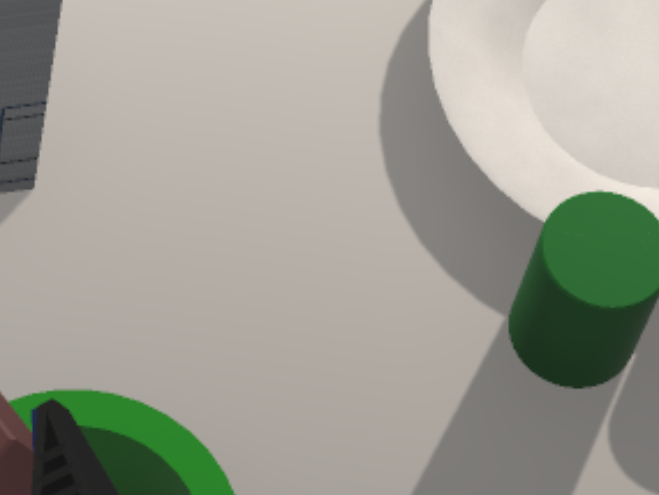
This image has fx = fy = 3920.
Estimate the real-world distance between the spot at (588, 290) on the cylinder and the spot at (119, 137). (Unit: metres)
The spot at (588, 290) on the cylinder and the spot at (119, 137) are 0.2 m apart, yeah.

0.2

